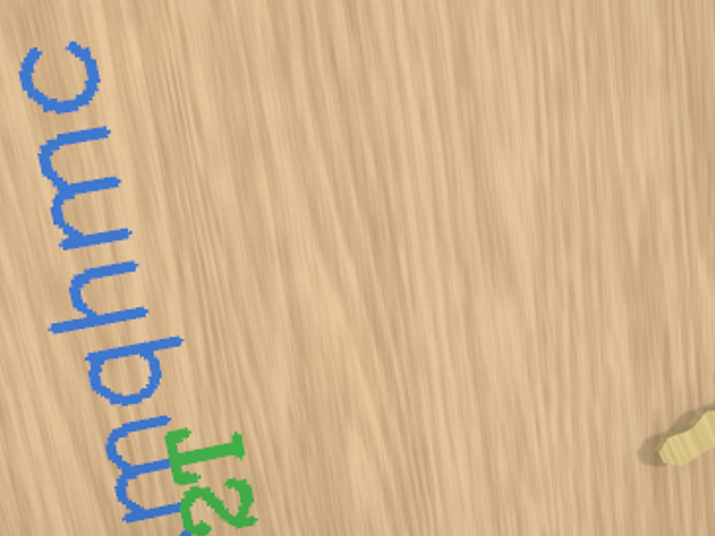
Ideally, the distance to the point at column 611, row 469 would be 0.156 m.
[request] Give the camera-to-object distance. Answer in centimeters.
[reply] 15.9
